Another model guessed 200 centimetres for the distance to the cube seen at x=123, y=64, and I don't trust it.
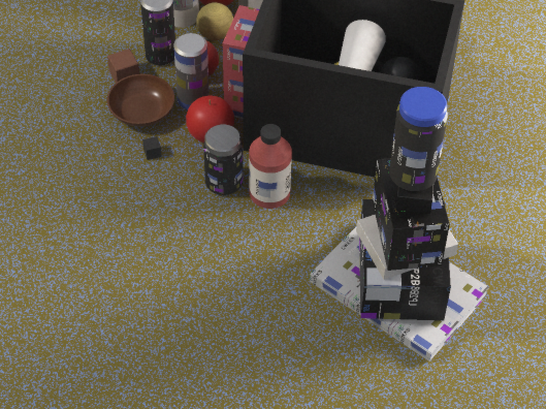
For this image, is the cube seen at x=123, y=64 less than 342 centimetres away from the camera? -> yes
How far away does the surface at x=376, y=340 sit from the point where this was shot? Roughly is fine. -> 192 centimetres
